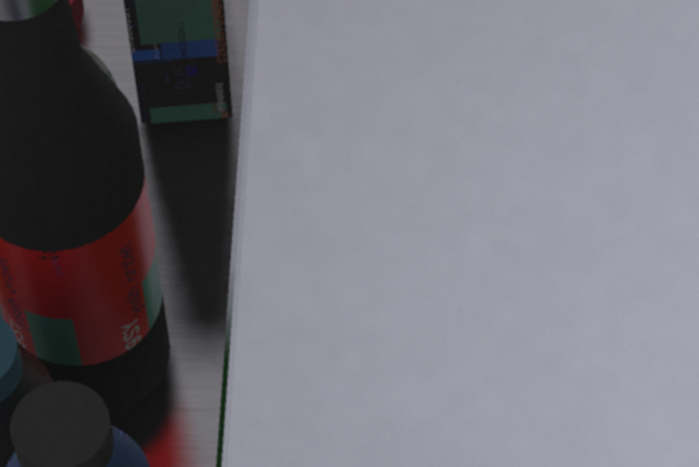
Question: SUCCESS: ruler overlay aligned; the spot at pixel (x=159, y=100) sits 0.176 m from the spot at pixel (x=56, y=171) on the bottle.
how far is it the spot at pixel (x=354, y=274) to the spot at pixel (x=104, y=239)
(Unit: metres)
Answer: 1.067 m.

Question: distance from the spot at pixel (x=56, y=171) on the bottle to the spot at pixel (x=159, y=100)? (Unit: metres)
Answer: 0.176 m.

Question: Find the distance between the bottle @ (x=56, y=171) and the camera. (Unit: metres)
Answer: 0.54 m.

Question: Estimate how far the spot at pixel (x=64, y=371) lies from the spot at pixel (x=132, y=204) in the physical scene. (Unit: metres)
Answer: 0.083 m.

